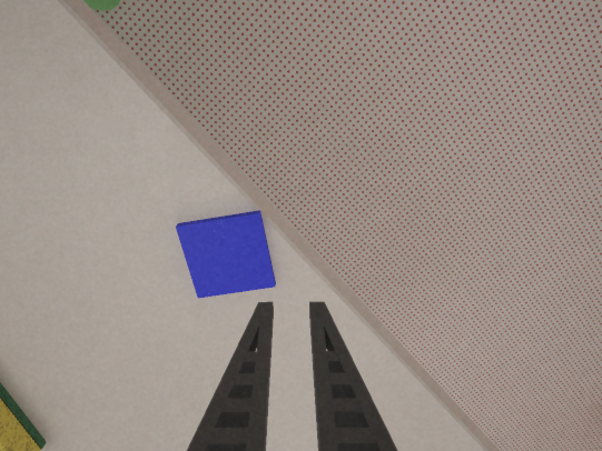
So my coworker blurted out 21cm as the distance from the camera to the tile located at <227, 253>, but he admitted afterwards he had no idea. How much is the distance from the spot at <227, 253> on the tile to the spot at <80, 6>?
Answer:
15cm
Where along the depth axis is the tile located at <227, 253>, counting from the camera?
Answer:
22.7cm
